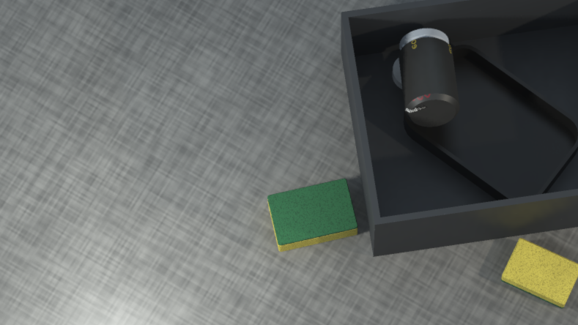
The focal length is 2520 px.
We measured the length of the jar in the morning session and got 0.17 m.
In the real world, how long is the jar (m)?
0.17 m
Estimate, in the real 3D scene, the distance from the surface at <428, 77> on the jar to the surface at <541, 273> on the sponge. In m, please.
~0.39 m
